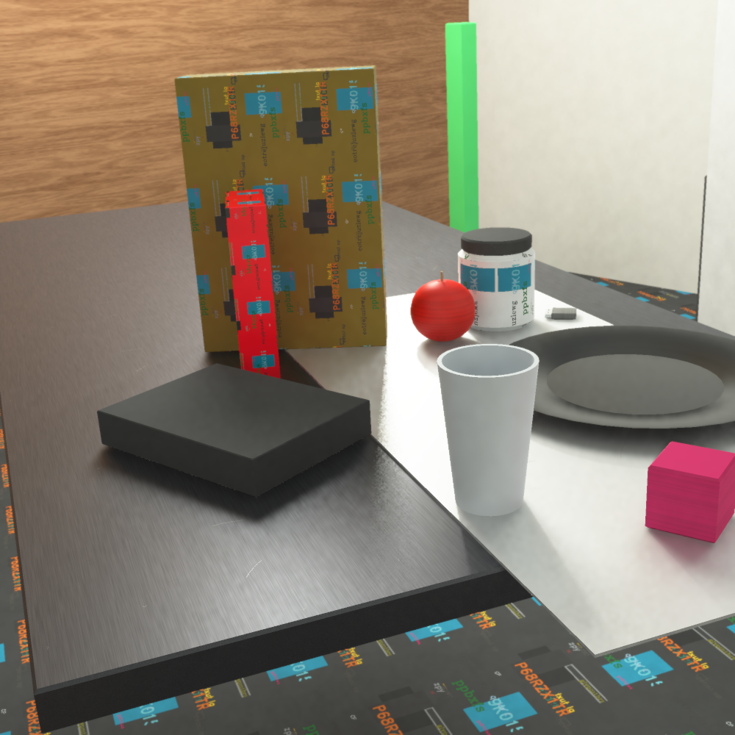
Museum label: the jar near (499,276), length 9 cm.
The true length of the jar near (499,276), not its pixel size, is 9 cm.
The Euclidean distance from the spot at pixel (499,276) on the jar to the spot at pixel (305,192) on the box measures 17 cm.
